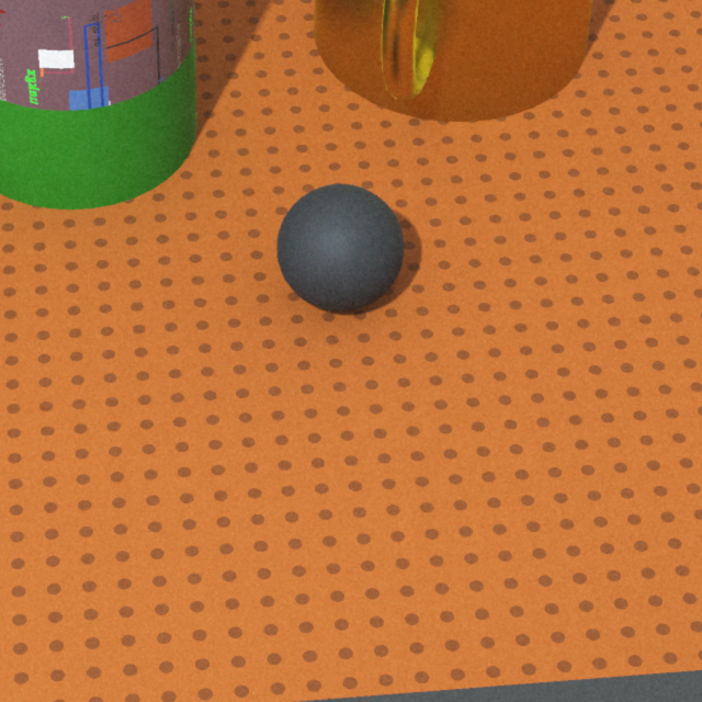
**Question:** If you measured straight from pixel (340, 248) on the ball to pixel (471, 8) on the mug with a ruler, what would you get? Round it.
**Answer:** Around 10 centimeters

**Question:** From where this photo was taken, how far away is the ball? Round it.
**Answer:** Around 68 centimeters

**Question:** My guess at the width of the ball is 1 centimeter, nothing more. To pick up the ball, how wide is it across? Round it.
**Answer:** Around 4 centimeters

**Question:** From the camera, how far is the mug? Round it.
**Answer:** Around 73 centimeters

